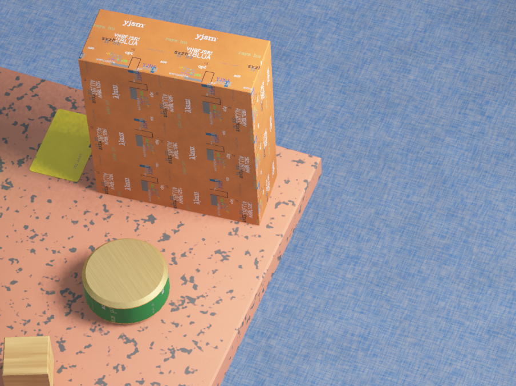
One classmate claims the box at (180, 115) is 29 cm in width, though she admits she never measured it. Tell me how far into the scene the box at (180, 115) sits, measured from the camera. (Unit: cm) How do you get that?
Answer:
Real size ≈ 19.6 cm
Edges: (84, 99), (275, 135)
Size in pixels = √((275 − 84)² + (135 − 99)²) = 194 px
Focal length ≈ 2540 px
Depth = focal length × real size ÷ size in pixels = 2540 × 19.6 ÷ 194 = 256.6 cm
